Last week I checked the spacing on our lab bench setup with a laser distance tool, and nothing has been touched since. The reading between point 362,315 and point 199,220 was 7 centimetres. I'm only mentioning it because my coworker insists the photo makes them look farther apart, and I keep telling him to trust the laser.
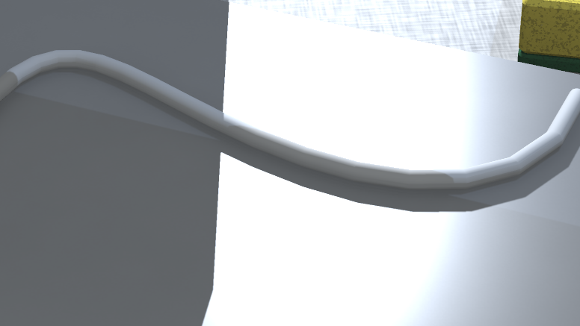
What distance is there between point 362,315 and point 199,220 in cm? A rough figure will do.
7 centimetres
